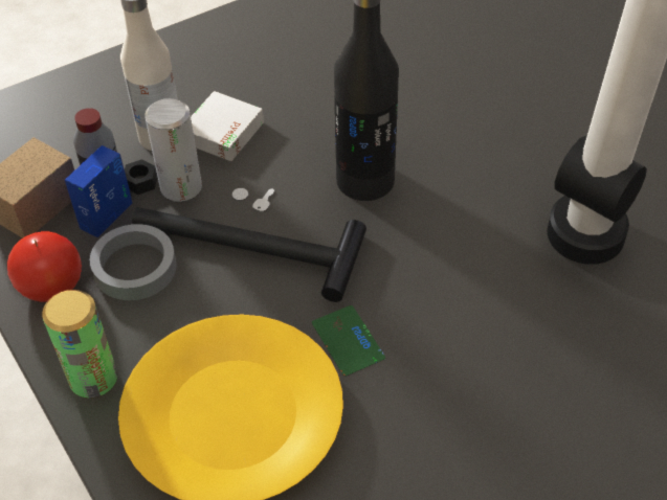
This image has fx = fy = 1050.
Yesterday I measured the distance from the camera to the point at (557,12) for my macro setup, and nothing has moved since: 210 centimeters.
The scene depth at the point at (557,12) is 210 centimeters.
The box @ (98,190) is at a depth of 168.4 centimeters.
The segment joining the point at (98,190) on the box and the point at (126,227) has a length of 7.3 centimeters.
